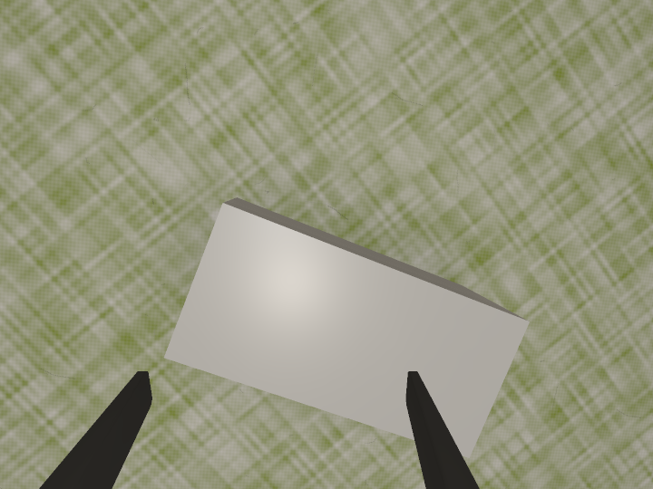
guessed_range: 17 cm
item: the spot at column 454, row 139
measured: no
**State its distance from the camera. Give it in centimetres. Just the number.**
18

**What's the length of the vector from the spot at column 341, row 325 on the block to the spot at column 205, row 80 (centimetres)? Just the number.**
10

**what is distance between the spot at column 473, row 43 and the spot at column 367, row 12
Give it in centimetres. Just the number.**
4

